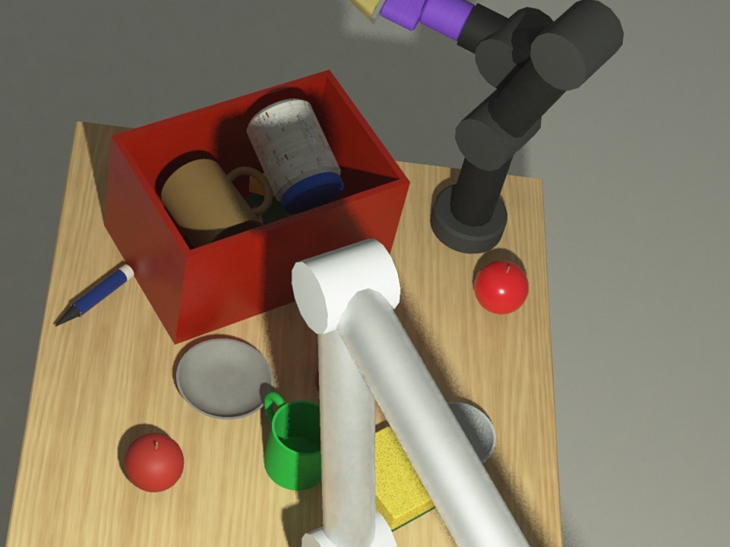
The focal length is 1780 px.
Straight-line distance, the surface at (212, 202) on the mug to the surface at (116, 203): 0.14 m.
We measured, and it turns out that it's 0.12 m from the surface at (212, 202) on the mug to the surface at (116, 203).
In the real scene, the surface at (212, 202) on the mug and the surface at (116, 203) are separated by 0.12 m, point to point.
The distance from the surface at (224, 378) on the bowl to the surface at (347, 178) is 0.28 m.
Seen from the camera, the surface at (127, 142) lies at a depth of 1.87 m.
